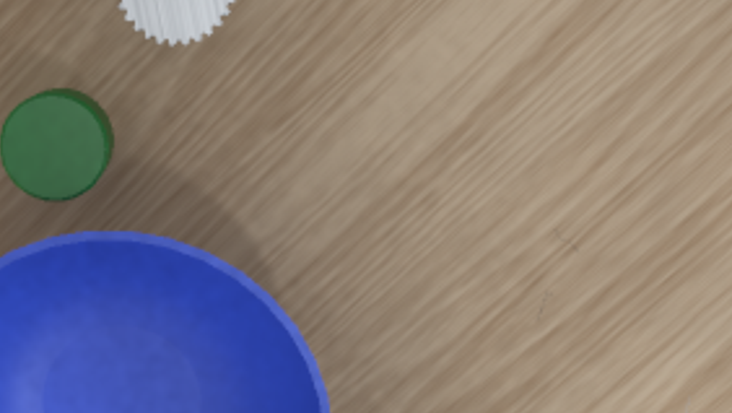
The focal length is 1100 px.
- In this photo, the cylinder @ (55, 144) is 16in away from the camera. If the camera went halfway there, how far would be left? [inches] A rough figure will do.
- 8in
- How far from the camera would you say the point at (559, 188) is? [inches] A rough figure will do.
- 18in
